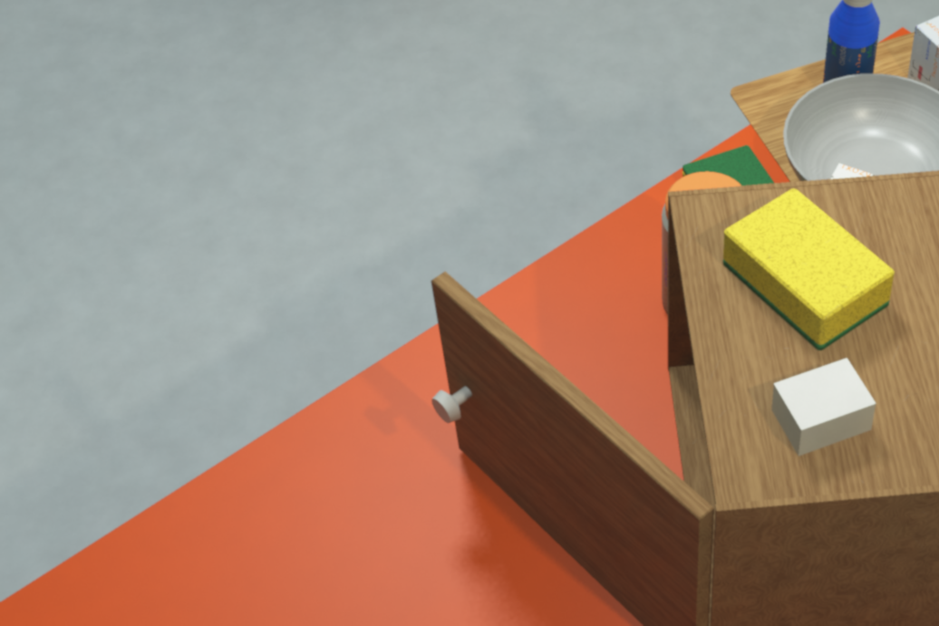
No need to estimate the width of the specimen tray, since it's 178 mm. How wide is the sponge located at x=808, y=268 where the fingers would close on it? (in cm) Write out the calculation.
Depth ≈ 118.3 cm
Endpoints: (770, 307), (842, 227)
Apparent size = √((842 - 770)² + (307 - 227)²) = 108 px
Focal length ≈ 1600 px
Actual size = depth · apparent size / focal length = 118.3 · 108 / 1600 = 8.0 cm
